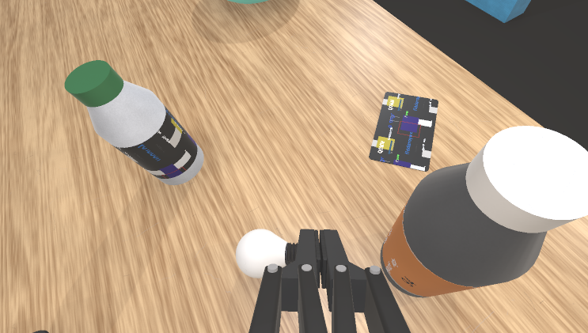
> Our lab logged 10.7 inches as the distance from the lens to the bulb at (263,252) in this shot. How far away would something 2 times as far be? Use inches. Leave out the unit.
21.4
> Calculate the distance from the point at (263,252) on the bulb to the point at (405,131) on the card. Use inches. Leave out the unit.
9.5
